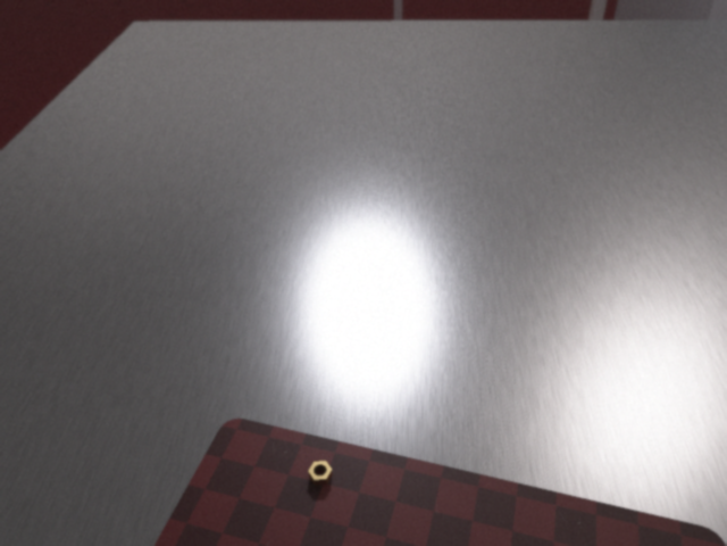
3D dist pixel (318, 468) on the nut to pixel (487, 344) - 6.6 inches
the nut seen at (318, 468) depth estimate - 16 inches
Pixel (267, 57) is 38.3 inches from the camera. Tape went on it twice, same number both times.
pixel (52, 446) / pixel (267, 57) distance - 27.9 inches
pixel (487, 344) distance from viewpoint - 19.5 inches
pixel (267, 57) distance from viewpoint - 38.3 inches
